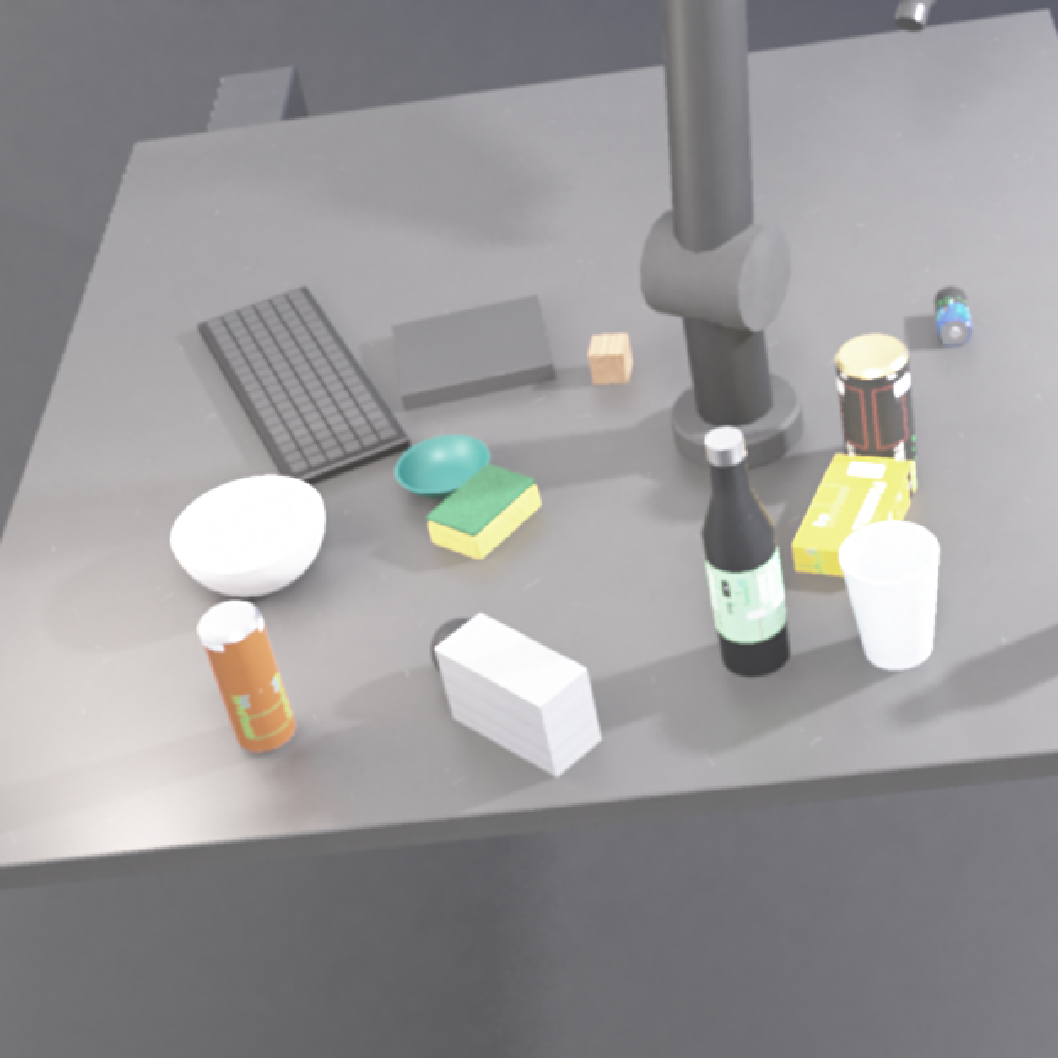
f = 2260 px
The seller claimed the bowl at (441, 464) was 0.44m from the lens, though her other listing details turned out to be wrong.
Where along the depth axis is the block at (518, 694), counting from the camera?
Roughly 1.84m.
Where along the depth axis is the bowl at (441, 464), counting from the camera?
Approximately 2.25m.
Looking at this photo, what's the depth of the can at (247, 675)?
Approximately 1.9m.
